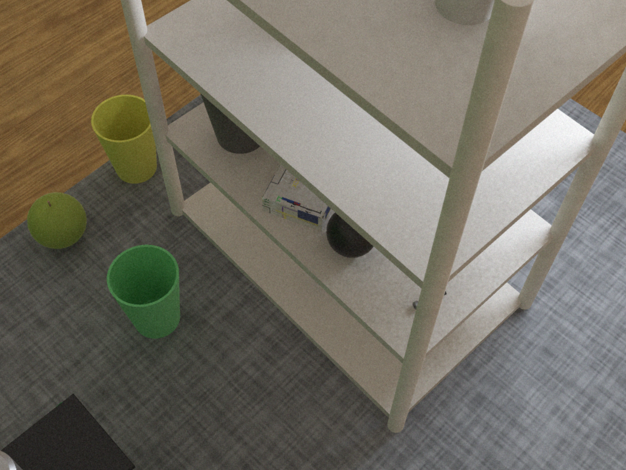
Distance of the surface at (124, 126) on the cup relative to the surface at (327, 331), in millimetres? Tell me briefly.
About 414 mm, straight-line.
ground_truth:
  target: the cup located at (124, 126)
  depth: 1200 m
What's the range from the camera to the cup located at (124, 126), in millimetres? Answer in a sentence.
I think there's been a mix-up: it looks like 1157 mm, not 1200 m.
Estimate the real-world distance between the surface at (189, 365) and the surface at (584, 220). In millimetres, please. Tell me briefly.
About 580 mm, straight-line.
